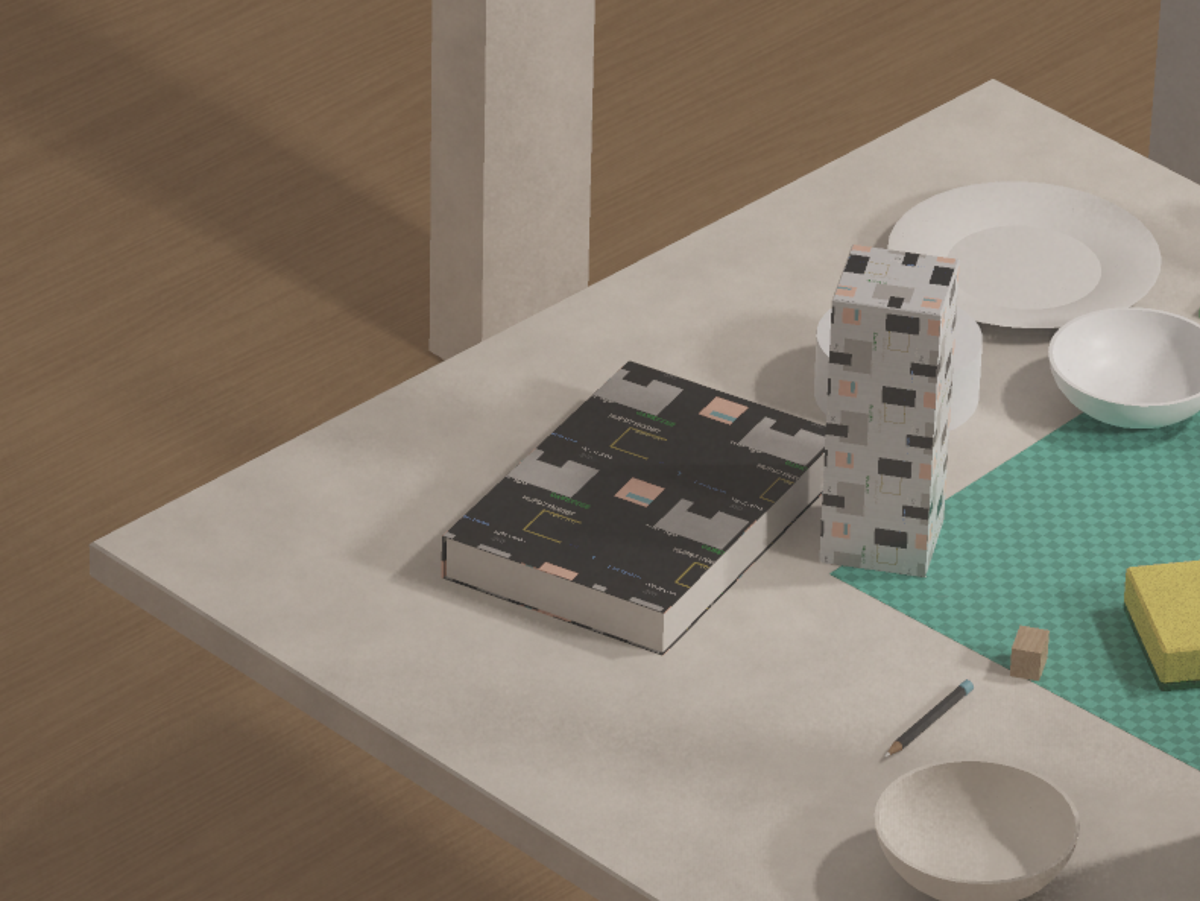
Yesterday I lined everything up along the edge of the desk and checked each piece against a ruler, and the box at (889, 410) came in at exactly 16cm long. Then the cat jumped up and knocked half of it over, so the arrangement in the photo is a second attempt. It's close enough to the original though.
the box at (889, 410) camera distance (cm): 306
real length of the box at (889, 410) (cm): 16
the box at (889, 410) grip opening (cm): 6
